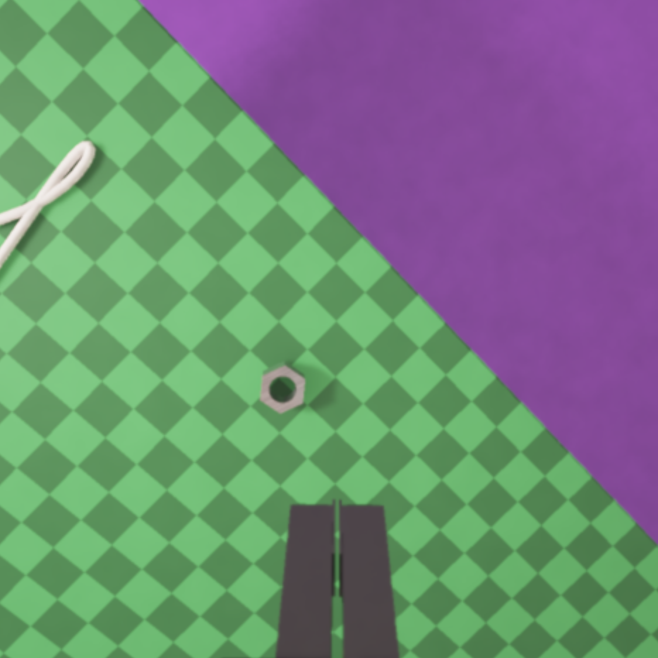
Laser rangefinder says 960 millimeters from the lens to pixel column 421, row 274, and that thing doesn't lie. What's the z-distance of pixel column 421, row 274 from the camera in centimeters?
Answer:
96 cm
